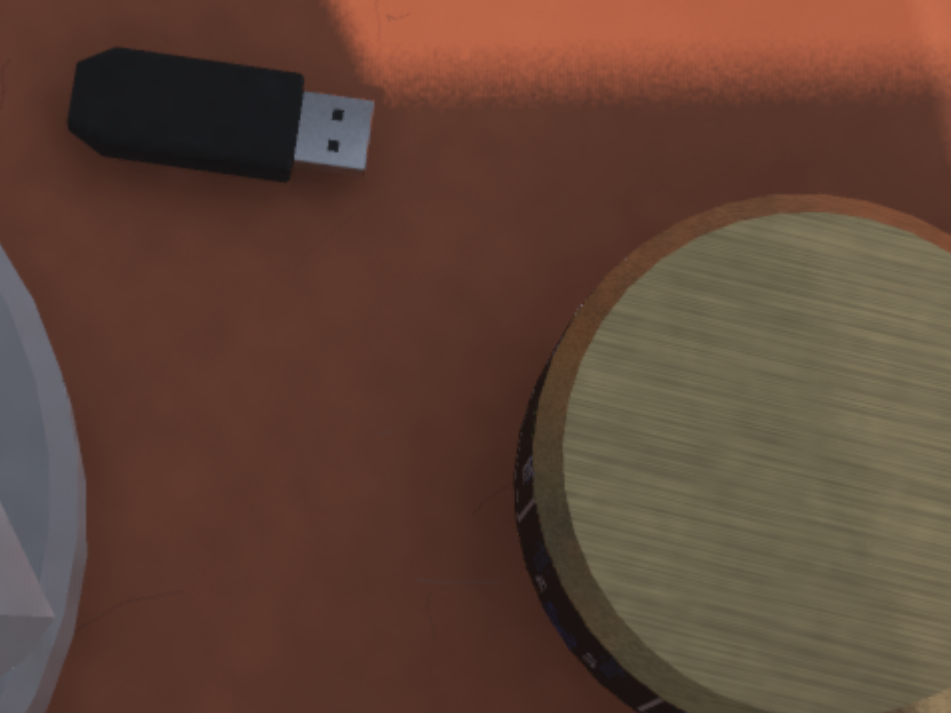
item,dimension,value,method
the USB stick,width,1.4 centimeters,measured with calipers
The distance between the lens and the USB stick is 33.5 centimeters.
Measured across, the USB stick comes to 1.4 centimeters.
